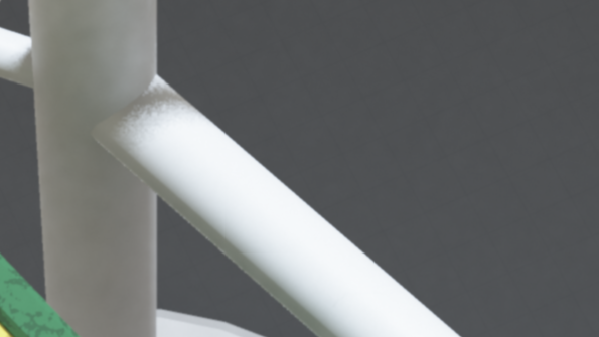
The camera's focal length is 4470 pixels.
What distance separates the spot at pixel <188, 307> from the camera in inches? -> 37.5 inches
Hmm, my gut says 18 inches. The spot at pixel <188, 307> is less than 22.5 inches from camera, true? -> no
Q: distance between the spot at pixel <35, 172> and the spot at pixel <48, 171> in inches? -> 11.7 inches
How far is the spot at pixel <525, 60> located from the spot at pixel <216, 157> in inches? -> 13.8 inches
